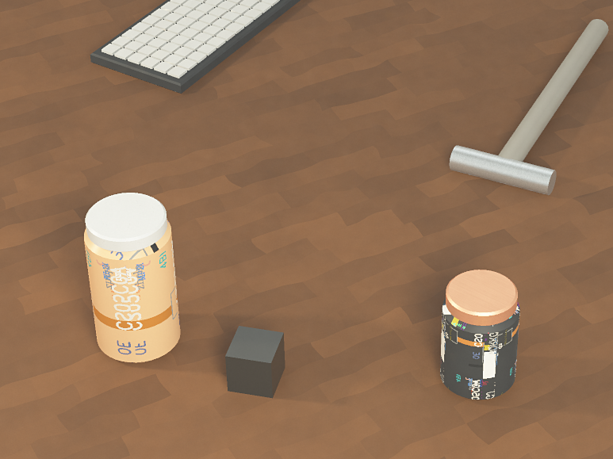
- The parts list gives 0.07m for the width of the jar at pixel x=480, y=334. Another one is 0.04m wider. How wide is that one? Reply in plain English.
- That comes to 0.11m.
